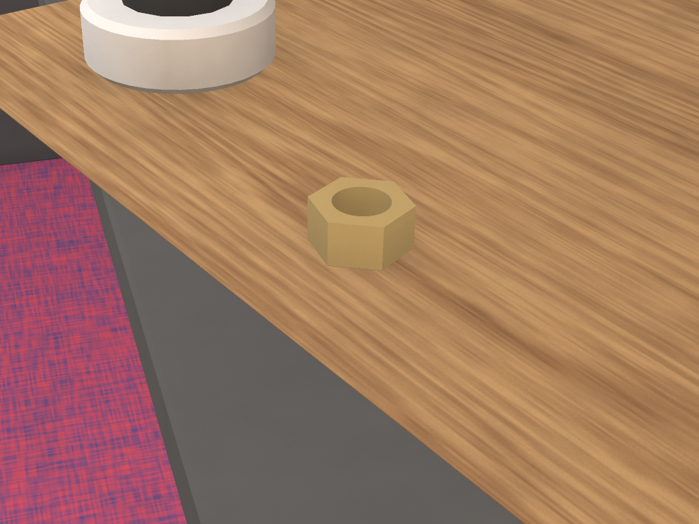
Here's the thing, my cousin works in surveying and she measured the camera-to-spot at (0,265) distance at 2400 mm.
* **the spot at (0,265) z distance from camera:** 2400 mm
